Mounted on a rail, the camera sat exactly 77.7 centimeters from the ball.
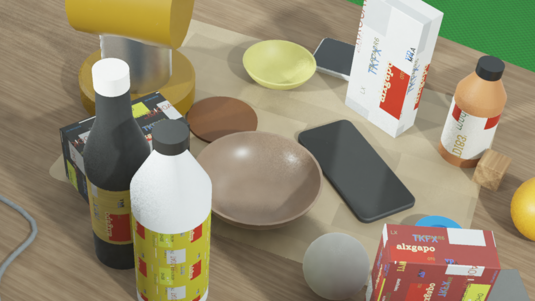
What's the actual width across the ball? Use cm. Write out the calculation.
Depth = 77.7 cm (given)
Opposite edges: (306, 281), (365, 251)
Apparent span = √((365 - 306)² + (281 - 251)²) = 66 px
Focal length ≈ 800 px
Real span = depth × apparent span / focal length = 77.7 × 66 / 800 = 6.4 cm
